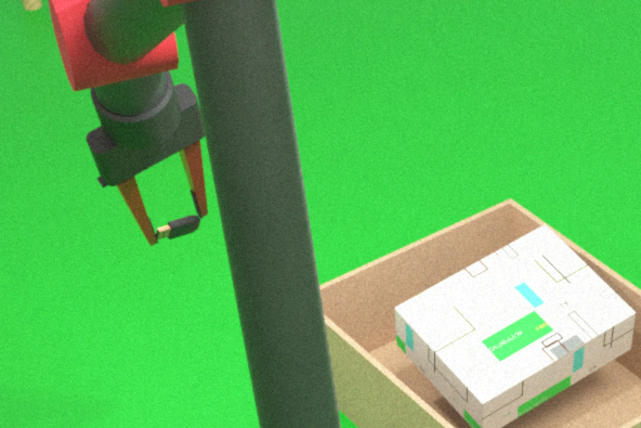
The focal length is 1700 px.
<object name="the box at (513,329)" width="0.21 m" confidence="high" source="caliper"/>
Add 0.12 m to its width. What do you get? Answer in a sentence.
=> It works out to 0.33 m.
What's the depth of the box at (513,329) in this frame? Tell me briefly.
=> 1.76 m.
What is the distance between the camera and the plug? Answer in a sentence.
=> That's 1.54 m.
